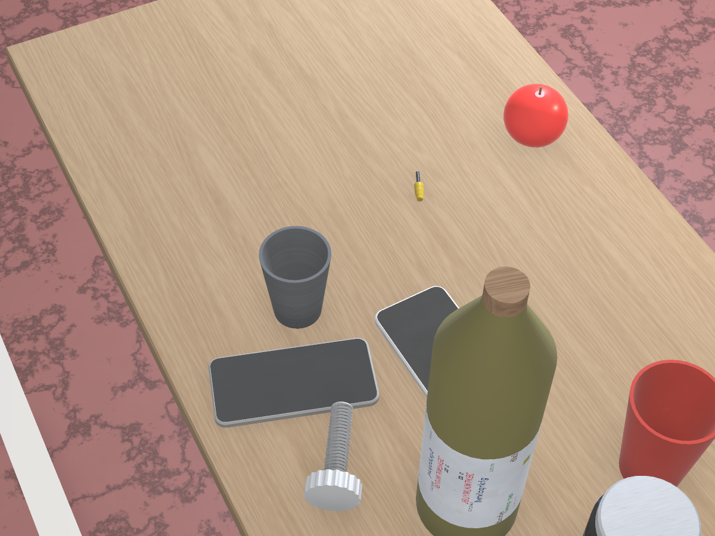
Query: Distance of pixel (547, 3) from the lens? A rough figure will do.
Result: 102 inches.
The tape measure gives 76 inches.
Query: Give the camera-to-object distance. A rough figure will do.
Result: 76 inches.
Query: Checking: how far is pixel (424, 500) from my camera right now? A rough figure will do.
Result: 29 inches.
